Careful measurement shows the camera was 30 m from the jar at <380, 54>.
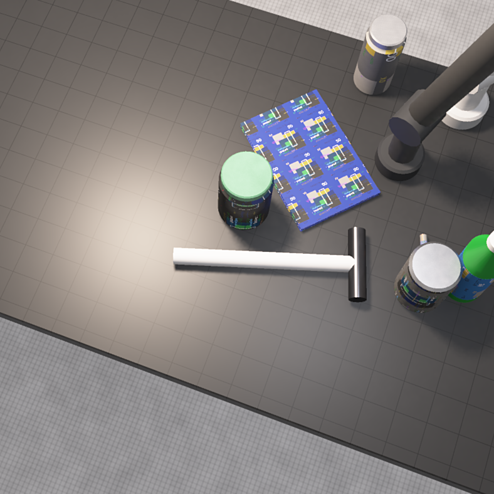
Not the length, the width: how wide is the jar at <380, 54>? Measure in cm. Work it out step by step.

30 m can't be right, so I'll go by the picture.
Depth: about 133.5 cm
Edge pixels: (361, 48), (398, 60)
Apparent span = sqrt((398 - 361)^2 + (60 - 48)^2) = 39 px
Focal length: about 880 px
Actual span = depth * apparent span / focal length = 133.5 * 39 / 880 = 5.9 cm
